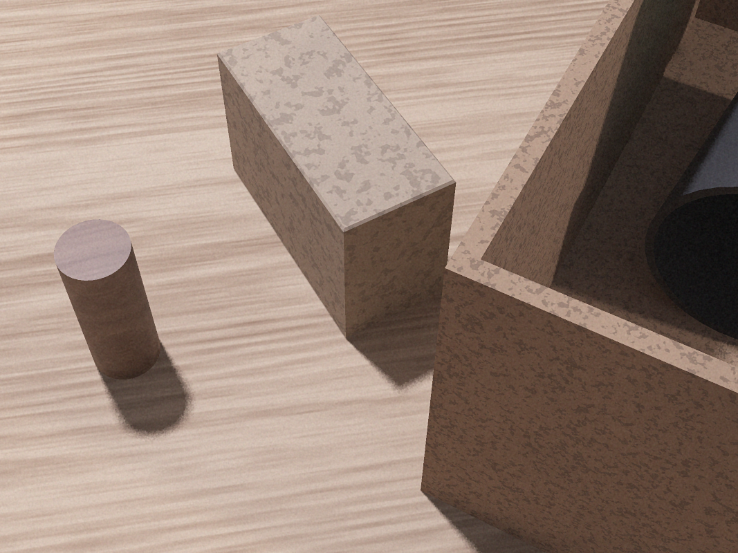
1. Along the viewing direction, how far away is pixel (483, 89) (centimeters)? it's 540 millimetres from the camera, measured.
That's 54 cm.
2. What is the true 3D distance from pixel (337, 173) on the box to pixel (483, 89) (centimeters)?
Straight line: 15.9 cm.
